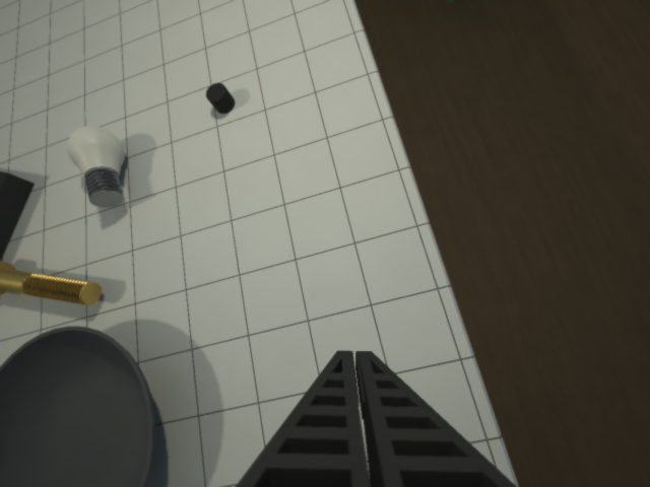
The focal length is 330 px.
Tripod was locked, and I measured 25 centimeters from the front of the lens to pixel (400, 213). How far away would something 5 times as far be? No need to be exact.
That comes to 125 centimeters.
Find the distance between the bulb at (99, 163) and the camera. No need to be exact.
The depth is 28 centimeters.
